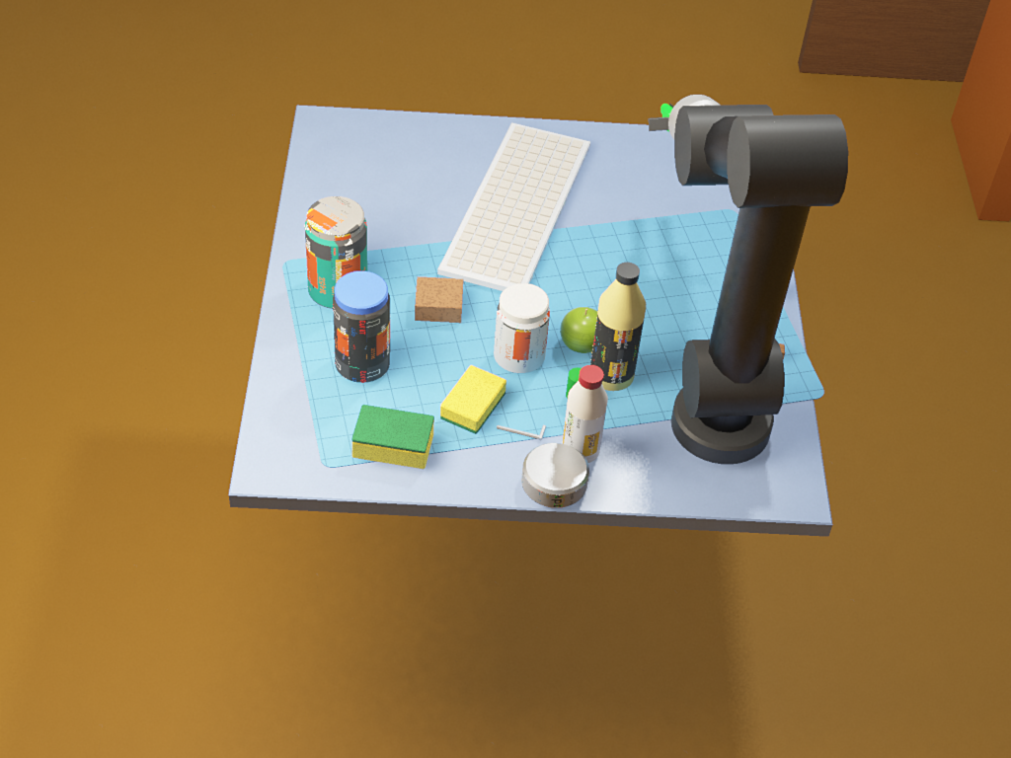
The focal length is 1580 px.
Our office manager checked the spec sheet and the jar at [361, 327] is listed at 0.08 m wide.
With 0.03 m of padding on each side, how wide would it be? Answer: 0.14 m
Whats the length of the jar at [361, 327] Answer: Approximately 0.17 m
